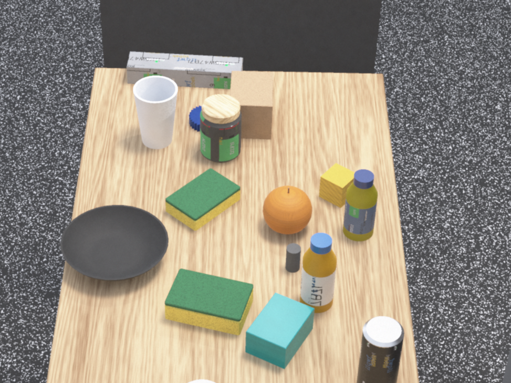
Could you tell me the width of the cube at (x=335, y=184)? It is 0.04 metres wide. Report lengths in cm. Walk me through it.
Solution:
True span: about 4.0 cm, as given
There's nothing to calculate: the width is 4.0 cm.
